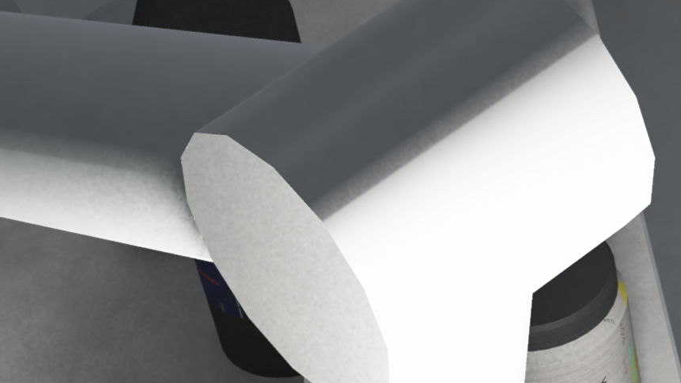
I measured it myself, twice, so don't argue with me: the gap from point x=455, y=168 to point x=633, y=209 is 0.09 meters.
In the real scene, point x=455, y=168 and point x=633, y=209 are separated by 0.09 meters, point to point.
